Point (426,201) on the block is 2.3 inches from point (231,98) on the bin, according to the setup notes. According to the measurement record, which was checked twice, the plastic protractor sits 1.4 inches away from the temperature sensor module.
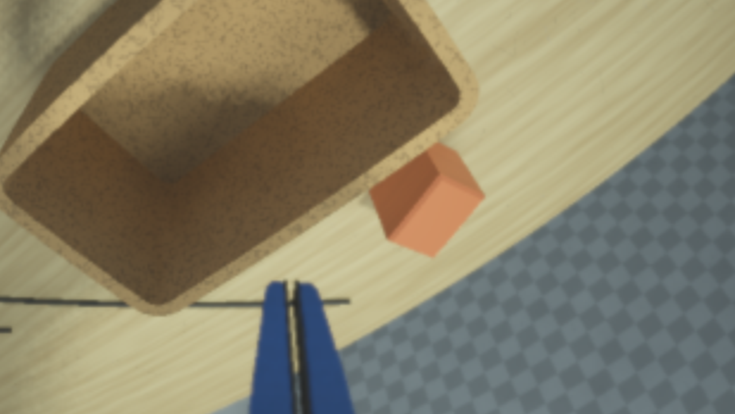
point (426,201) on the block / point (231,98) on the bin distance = 2.3 inches
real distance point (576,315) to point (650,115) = 12.1 inches
